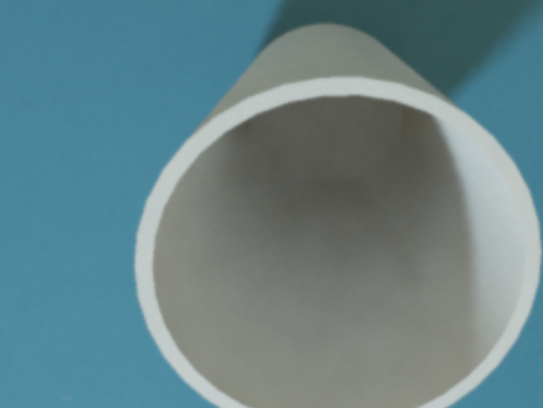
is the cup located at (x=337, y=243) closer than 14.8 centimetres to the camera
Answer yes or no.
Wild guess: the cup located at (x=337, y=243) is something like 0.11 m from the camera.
no
